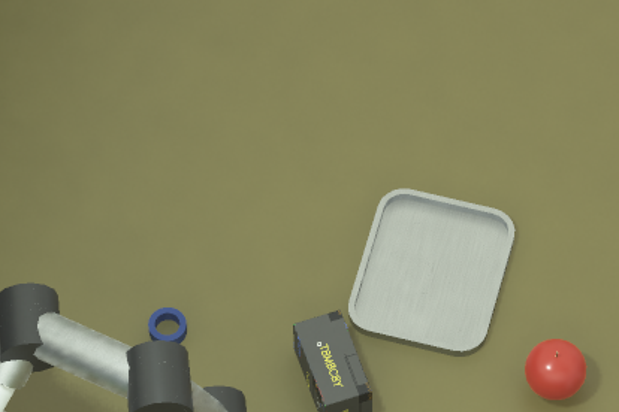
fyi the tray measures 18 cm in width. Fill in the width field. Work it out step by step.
True size = 18.0 cm (from the question)
No estimate is needed, so the answer is 18.0 cm.
